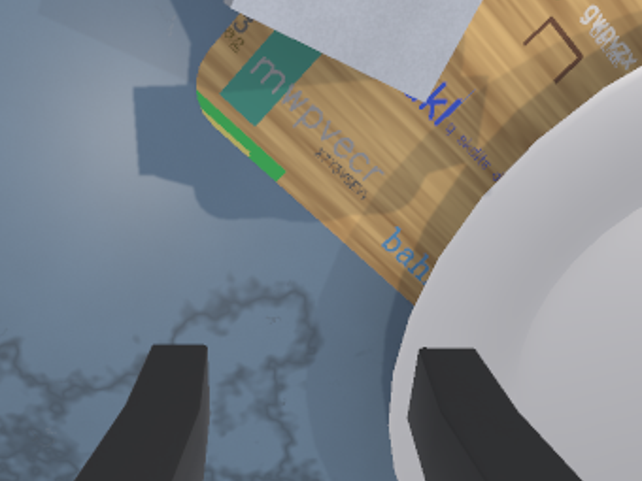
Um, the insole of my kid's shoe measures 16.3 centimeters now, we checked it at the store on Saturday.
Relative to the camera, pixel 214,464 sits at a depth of 22.7 centimeters.
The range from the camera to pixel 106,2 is 16.3 centimeters.
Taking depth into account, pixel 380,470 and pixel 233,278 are 10 centimeters apart.
